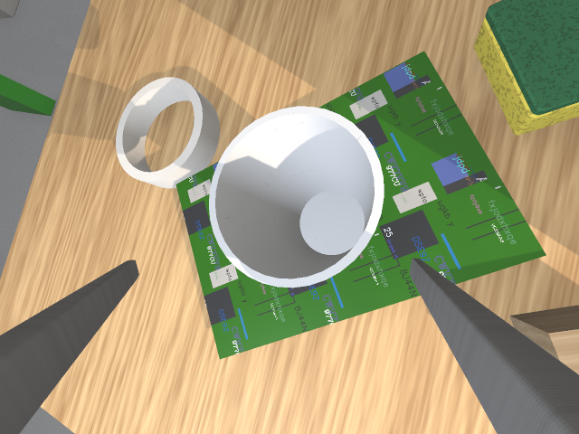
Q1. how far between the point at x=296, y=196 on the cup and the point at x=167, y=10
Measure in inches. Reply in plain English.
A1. ~10.4 in

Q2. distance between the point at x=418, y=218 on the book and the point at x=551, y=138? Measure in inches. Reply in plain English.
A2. They're about 3.5 in apart.

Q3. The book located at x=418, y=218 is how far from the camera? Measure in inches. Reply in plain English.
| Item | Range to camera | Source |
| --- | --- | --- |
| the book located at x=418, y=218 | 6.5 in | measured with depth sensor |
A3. From what you told me, 6.5 in.

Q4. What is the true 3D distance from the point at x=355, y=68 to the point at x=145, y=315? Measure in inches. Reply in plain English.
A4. 10.3 in

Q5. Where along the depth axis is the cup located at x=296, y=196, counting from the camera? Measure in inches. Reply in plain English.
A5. The camera is 6.7 in from the cup located at x=296, y=196.

